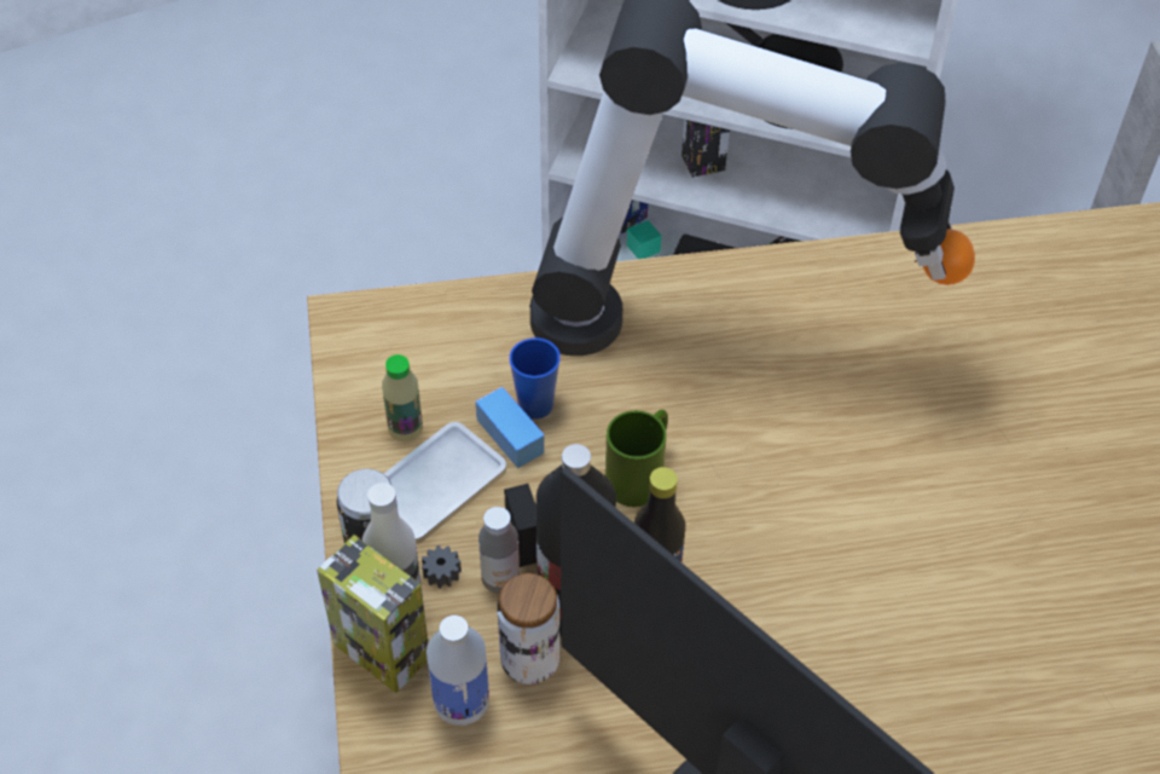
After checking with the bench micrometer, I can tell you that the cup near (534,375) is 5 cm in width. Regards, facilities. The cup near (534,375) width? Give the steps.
Actual span ≈ 5.0 cm (as stated)
So the width is 5.0 cm.
